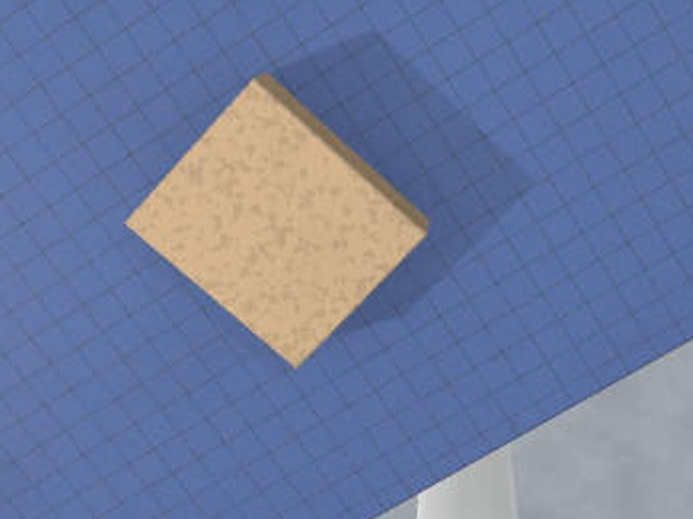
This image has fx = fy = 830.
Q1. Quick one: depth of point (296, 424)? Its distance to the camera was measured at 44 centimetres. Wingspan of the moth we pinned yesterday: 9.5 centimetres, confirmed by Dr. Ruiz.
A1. 44 centimetres from the camera.

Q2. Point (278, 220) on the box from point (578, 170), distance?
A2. I get 14.1 centimetres.

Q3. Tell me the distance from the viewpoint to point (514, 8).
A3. 36.3 centimetres from the camera.

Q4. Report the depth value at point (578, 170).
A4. 38.2 centimetres.

